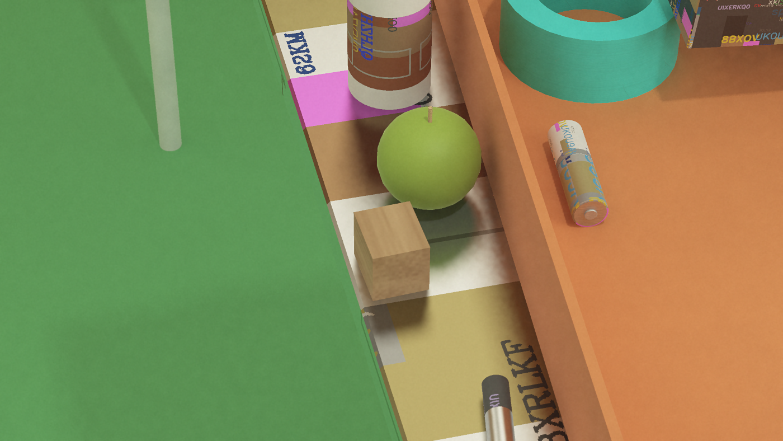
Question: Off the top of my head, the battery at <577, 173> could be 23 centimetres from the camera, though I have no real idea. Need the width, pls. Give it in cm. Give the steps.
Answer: Depth: about 115.7 cm
Edge pixels: (560, 179), (594, 167)
Size in the image = sqrt((594 - 560)^2 + (179 - 167)^2) = 36 px
Focal length: about 2030 px
Physical size = depth * size in the image / focal length = 115.7 * 36 / 2030 = 2.1 cm
